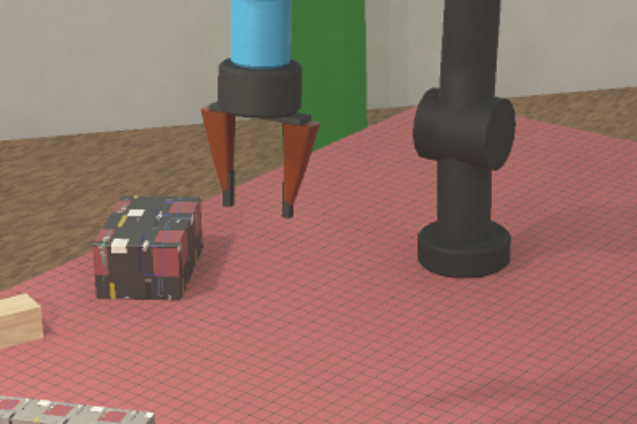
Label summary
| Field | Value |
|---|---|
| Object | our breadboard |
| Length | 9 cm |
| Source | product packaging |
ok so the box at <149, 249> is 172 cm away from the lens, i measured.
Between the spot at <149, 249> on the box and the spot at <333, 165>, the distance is 40 cm.
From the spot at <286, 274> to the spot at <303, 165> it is 40 cm.
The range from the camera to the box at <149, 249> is 172 cm.
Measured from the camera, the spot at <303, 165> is 140 cm away.
